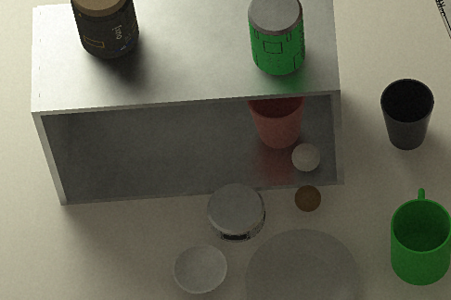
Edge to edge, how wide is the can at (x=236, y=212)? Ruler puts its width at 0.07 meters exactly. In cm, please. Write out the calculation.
True size = 7.0 cm (from the question)
There's nothing to calculate: the width is 7.0 cm.
